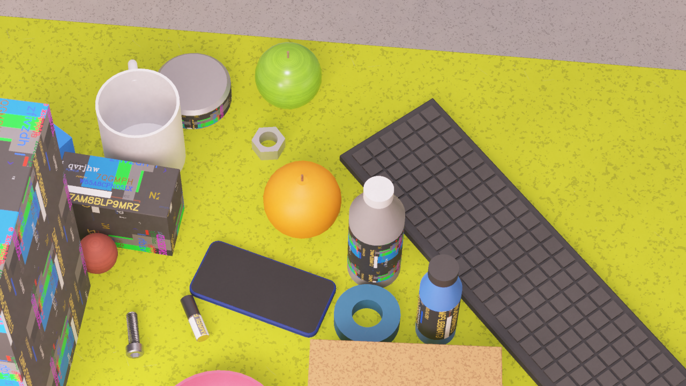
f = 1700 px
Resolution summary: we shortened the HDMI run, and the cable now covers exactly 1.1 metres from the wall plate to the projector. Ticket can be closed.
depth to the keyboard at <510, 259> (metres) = 1.79
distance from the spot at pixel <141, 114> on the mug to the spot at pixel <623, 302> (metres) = 0.56
